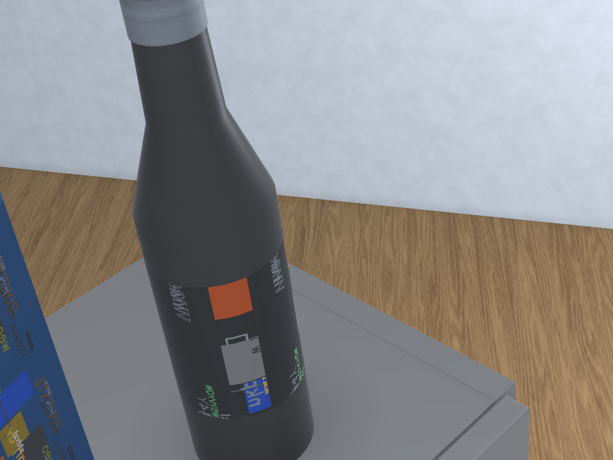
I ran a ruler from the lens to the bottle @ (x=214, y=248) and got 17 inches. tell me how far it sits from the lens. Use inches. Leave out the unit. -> 17
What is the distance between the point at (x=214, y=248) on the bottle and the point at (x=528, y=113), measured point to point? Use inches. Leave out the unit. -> 119.6
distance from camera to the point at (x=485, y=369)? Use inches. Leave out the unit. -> 22
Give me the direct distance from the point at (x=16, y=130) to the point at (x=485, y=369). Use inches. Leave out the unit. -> 153.6
